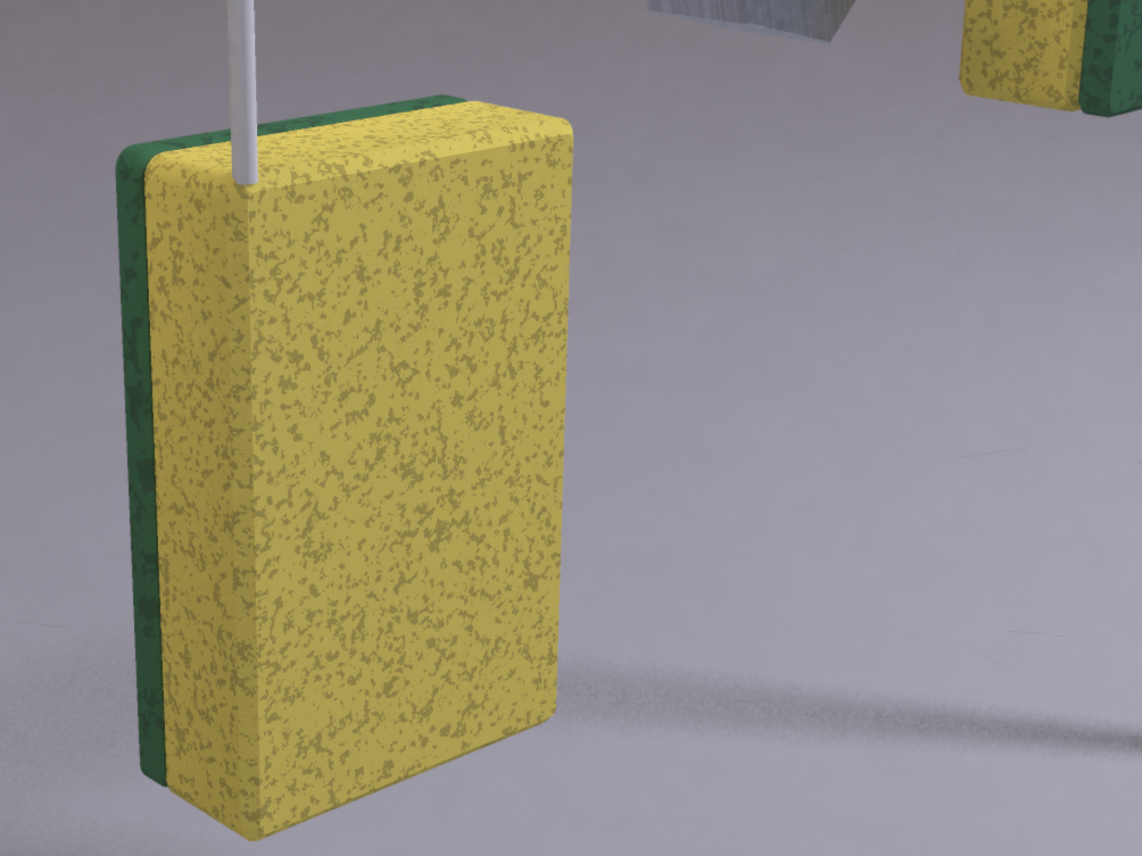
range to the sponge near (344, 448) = 301 mm.
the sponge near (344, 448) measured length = 101 mm.
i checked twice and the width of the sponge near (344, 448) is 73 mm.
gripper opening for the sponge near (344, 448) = 73 mm.
